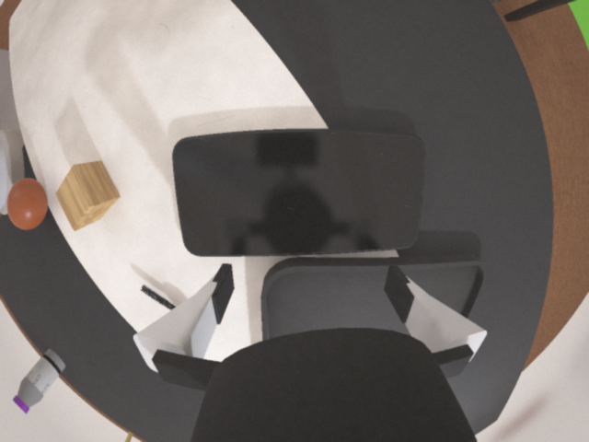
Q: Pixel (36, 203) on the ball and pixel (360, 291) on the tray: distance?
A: 254 mm.
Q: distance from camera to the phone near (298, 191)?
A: 118 mm.
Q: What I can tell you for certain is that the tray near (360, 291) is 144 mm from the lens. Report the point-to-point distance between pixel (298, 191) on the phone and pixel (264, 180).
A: 18 mm.
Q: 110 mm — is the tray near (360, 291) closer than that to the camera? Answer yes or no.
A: No.
